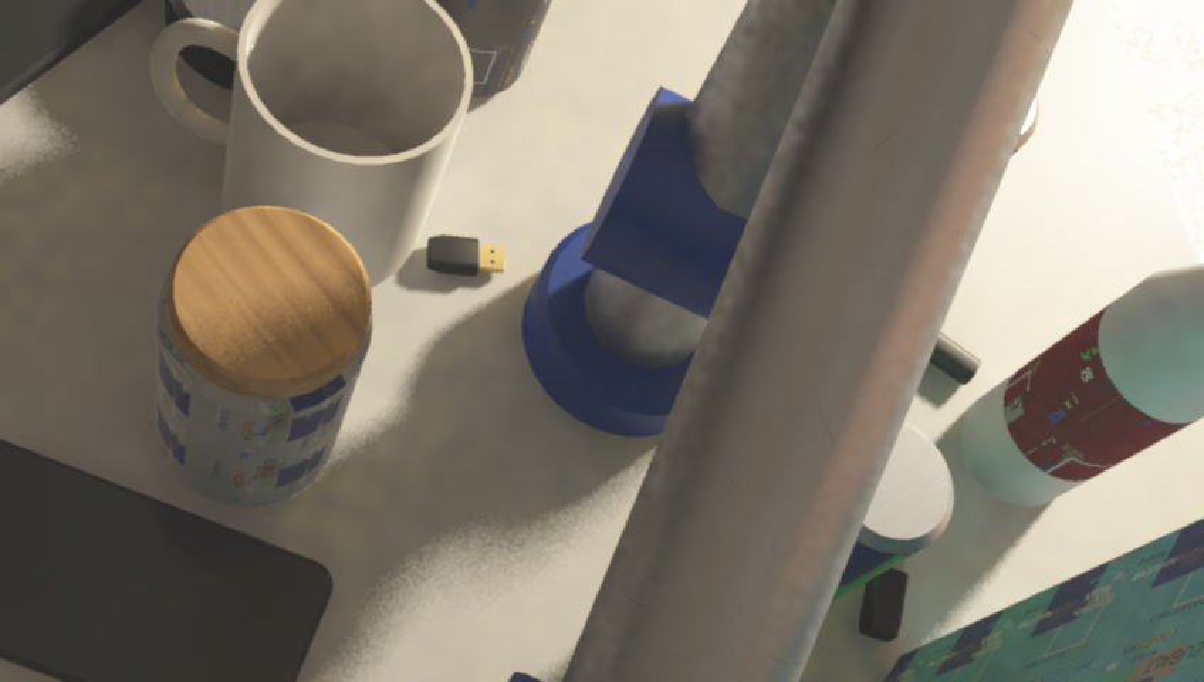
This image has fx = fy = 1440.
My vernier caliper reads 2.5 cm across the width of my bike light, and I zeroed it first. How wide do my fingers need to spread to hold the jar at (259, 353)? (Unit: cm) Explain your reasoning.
Distance ≈ 49.9 cm
Edge pixels: (156, 353), (364, 359)
Size in pixels = √((364 − 156)² + (359 − 353)²) = 208 px
Physical size = distance × size in pixels / focal length = 49.9 × 208 / 1440 = 7.2 cm
